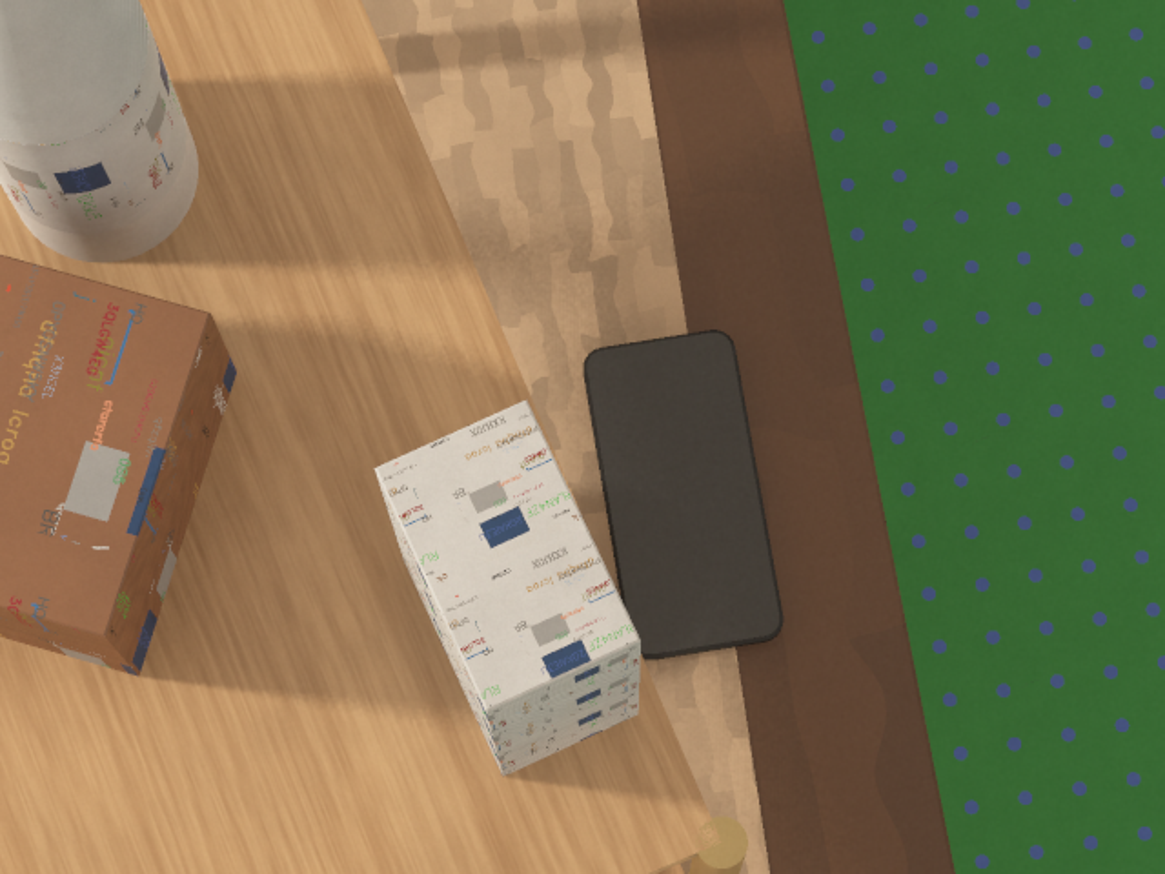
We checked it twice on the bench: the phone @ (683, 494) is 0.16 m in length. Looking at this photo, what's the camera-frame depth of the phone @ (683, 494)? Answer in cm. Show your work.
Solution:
Physical size = 16.0 cm (from the question)
Edge pixels: (657, 340), (709, 650)
Size in pixels = sqrt((709 - 657)^2 + (650 - 340)^2) = 314 px
Focal length: about 3400 px
Depth = focal length * physical size / size in pixels = 3400 * 16.0 / 314 = 173.2 cm
